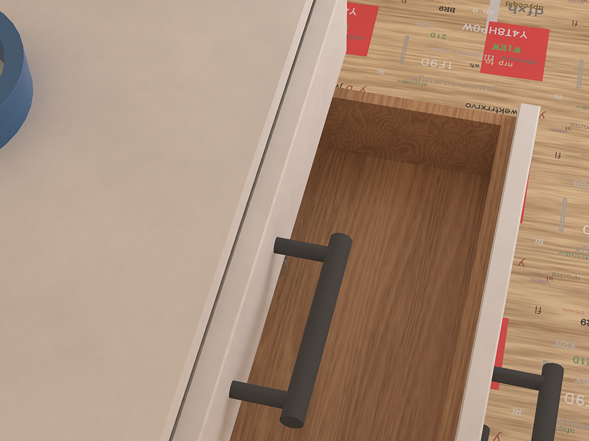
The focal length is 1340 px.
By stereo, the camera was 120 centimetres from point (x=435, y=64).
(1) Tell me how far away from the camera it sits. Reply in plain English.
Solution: The camera is separated from point (x=435, y=64) by 120 centimetres.
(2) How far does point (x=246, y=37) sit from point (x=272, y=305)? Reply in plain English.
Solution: A string stretched from point (x=272, y=305) to point (x=246, y=37) would measure 16.6 centimetres.
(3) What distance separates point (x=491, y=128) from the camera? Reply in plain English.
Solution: The depth of point (x=491, y=128) is 76.4 centimetres.
